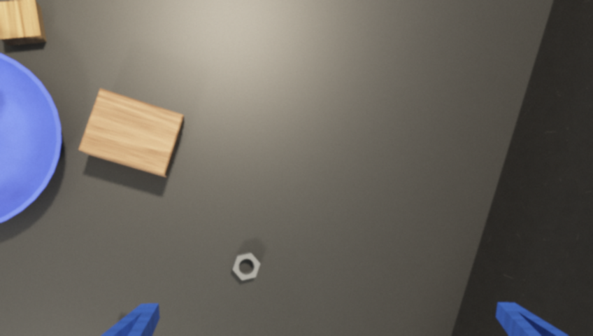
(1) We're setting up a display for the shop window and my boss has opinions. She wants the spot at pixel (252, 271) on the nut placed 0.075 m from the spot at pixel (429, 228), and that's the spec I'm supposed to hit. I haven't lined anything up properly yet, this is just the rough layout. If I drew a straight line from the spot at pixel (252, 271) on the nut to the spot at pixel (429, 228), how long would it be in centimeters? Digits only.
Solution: 16.3
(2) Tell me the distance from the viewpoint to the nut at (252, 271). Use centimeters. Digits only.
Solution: 37.2
